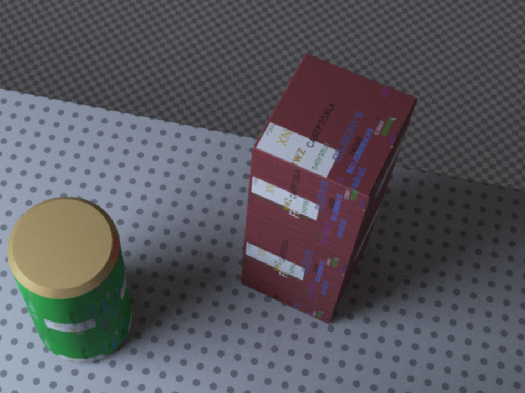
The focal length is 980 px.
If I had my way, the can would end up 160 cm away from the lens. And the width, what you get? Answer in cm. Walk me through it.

Distance from the camera ≈ 57.8 cm
Endpoints: (24, 300), (122, 258)
Apparent span = √((122 - 24)² + (300 - 258)²) = 107 px
True span = distance from the camera · apparent span / focal length = 57.8 · 107 / 980 = 6.3 cm
